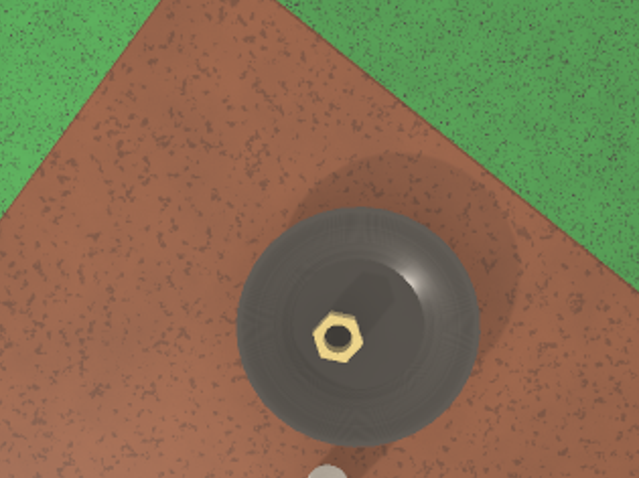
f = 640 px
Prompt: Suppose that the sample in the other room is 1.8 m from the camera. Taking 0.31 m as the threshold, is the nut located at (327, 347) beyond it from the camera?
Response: yes

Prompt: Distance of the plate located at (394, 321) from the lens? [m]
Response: It's 0.379 m away.

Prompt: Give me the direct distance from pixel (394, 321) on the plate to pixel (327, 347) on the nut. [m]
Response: Straight line: 0.043 m.

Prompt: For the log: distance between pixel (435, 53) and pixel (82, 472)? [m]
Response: 0.943 m or so.

